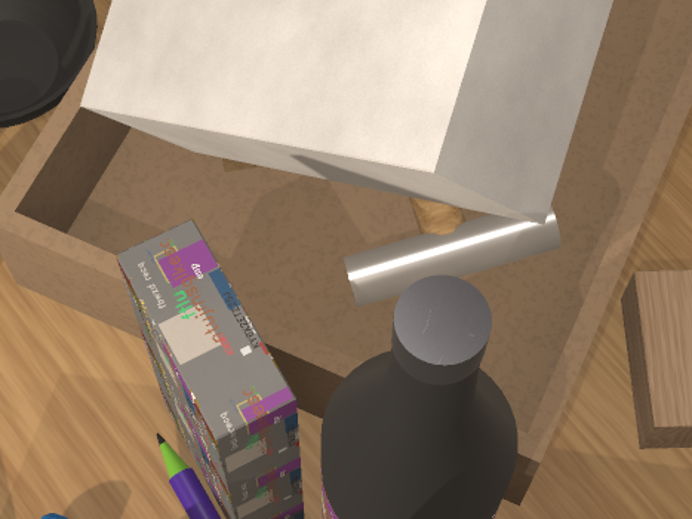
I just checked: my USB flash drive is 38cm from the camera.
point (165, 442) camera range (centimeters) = 69
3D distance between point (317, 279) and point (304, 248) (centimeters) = 2
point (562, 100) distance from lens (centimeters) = 57
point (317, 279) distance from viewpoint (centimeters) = 74
